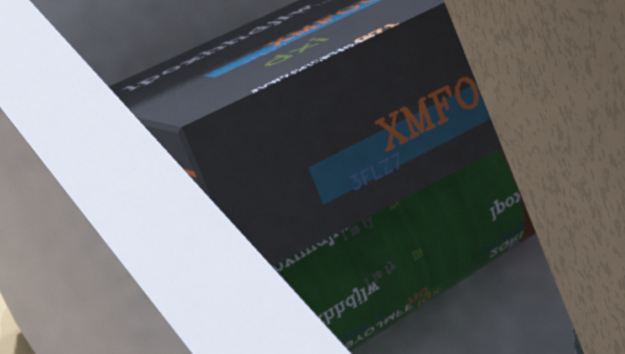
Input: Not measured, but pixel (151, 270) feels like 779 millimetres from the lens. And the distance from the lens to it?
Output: 133 millimetres
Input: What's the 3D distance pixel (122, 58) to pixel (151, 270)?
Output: 194 millimetres
